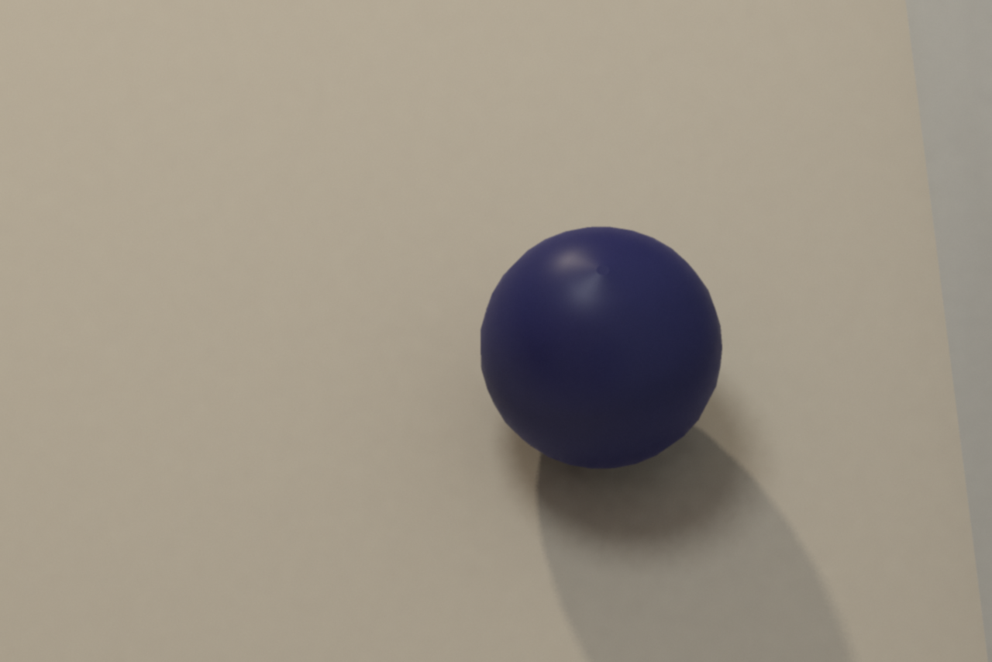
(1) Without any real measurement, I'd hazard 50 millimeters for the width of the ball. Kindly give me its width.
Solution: Roughly 47 millimeters
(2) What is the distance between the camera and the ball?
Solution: Roughly 490 millimeters
